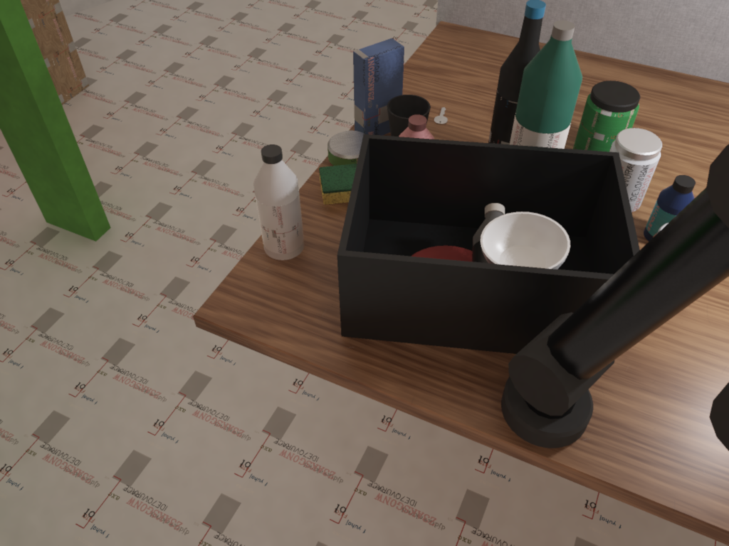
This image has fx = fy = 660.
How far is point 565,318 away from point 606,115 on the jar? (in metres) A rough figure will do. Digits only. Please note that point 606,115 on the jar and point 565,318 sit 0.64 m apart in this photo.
0.64
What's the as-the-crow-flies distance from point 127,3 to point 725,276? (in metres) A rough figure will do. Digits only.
4.29
